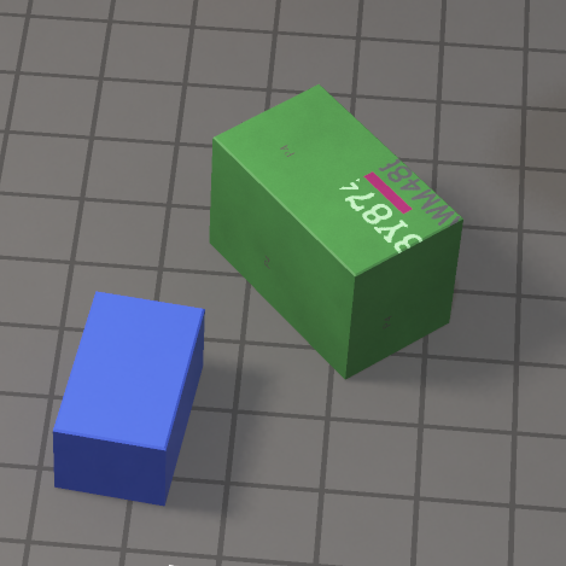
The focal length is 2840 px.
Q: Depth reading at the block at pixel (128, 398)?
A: 4.3 feet
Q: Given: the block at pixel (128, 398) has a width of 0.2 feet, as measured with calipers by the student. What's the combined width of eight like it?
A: 1.6 feet
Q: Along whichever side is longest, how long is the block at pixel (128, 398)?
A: 0.3 feet
